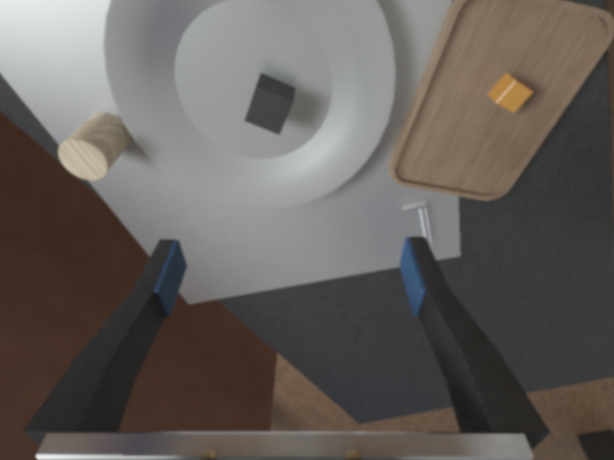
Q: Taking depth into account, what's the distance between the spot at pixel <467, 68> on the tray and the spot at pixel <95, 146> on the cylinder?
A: 345 mm
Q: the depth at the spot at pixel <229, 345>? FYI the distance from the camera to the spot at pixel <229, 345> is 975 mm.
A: 975 mm
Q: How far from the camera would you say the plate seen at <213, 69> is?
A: 339 mm
